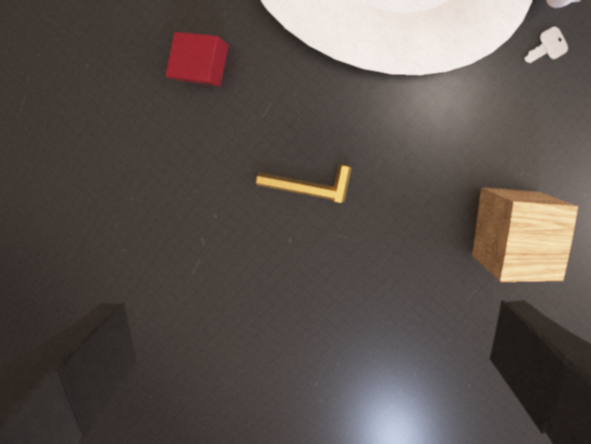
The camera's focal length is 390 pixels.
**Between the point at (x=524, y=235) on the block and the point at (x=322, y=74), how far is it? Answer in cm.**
18

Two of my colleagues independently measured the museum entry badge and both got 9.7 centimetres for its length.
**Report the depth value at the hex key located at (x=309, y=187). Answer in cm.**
27.6

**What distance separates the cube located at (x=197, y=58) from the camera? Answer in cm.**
23.5

